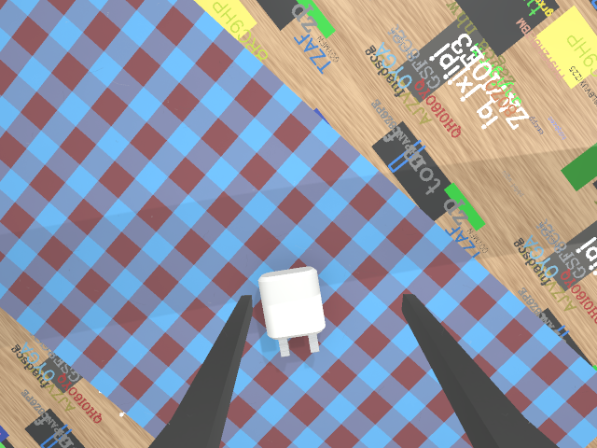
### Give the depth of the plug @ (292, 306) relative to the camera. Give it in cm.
21.9 cm

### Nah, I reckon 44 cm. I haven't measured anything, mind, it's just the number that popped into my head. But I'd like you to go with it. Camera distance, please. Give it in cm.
21.9 cm

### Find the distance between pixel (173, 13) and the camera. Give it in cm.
22.5 cm

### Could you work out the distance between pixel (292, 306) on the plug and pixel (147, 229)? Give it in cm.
12.4 cm

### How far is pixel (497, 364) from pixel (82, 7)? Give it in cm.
40.5 cm

